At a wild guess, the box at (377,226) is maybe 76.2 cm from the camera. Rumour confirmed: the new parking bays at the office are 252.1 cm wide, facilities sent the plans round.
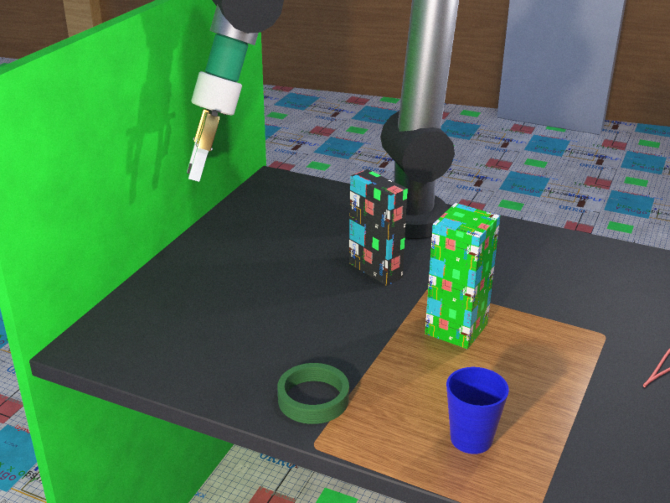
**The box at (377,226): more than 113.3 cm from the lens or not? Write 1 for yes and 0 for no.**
1

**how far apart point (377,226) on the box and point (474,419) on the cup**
41.3 cm

